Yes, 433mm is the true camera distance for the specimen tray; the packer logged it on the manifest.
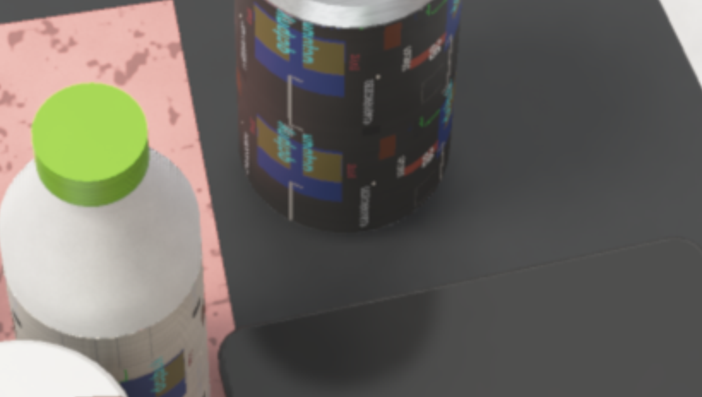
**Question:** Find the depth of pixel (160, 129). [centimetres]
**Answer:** Approx. 98.1 centimeters.

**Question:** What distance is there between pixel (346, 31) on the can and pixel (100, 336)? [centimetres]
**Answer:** Approx. 10.9 centimeters.

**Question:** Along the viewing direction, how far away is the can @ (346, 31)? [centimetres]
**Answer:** Approx. 86.2 centimeters.

